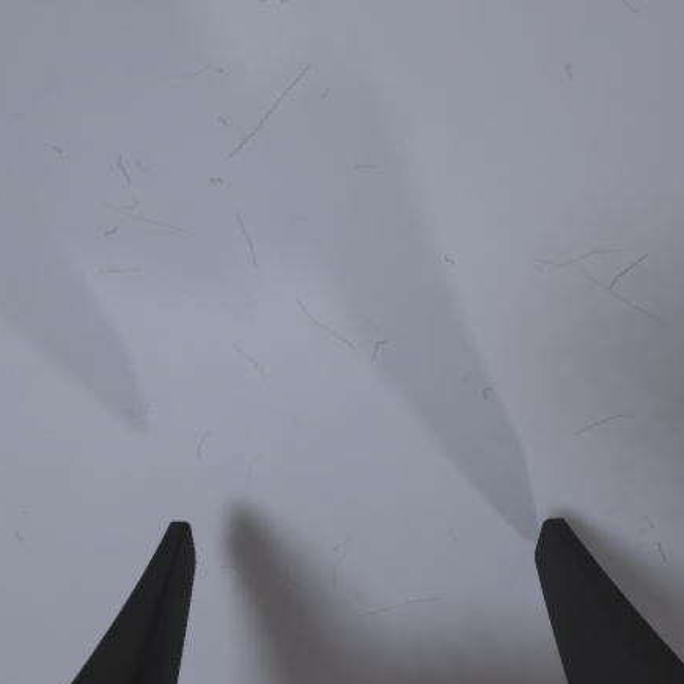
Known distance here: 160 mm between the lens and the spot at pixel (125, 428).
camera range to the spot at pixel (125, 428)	160 mm
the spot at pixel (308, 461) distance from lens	154 mm
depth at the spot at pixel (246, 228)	150 mm
